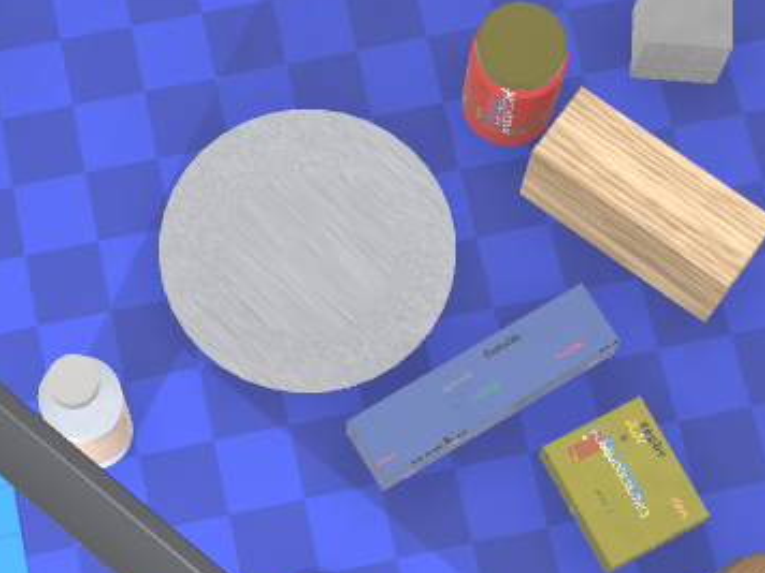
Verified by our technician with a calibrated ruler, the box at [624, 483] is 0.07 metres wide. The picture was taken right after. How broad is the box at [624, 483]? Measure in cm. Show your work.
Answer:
Real size = 7.0 cm (from the question)
So the width is 7.0 cm.
